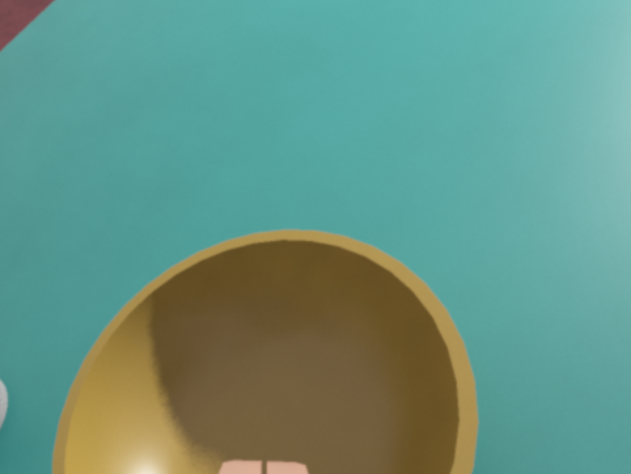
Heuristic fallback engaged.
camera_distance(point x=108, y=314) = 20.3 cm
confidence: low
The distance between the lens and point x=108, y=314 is 16.9 cm.
